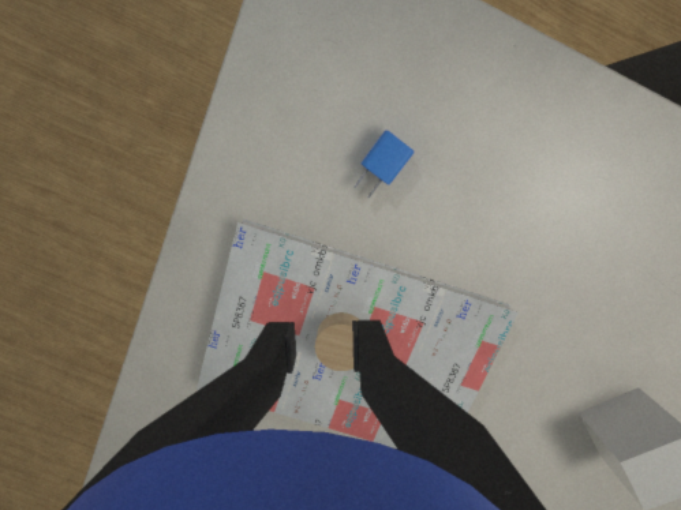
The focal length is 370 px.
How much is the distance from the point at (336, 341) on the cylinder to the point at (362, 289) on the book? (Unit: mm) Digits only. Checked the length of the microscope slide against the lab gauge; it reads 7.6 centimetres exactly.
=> 45
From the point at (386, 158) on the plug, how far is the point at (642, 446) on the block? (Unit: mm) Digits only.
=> 292
